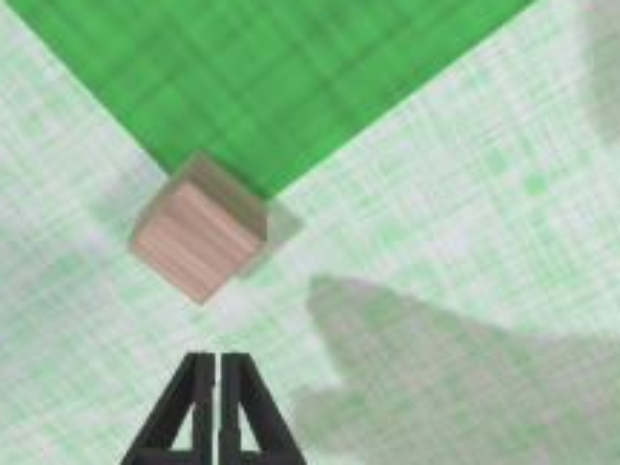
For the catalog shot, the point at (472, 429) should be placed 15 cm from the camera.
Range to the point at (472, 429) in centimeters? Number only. 21
